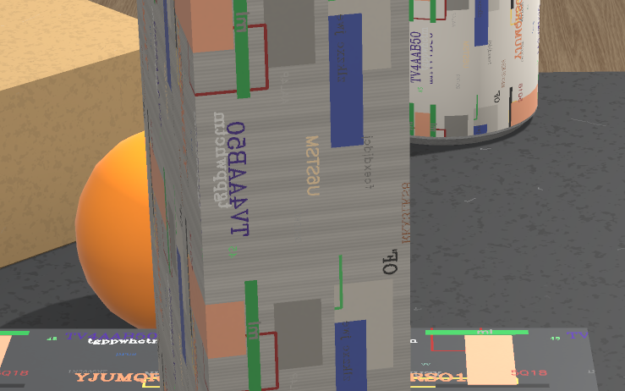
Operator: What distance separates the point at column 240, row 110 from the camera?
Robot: About 350 mm.
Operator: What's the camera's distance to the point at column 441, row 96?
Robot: About 783 mm.
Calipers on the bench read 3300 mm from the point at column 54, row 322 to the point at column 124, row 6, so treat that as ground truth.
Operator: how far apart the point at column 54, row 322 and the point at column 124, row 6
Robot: 3300 mm.
